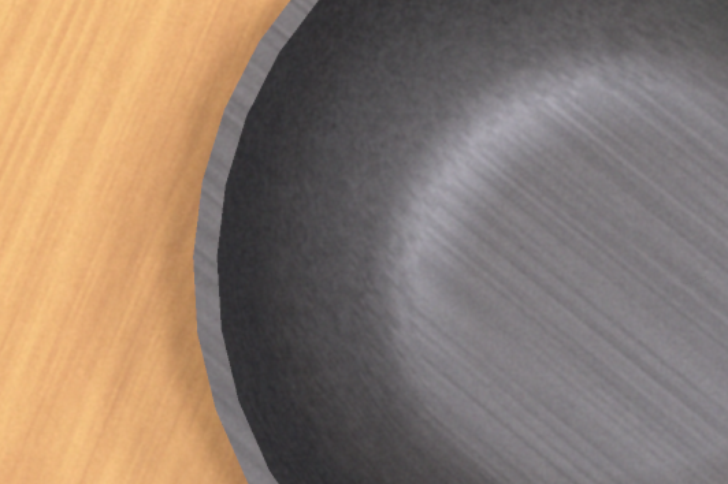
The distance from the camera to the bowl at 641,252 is 30.6 cm.
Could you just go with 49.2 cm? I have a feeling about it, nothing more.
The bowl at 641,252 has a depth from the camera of 30.6 cm.
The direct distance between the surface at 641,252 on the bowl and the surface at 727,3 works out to 3.6 cm.
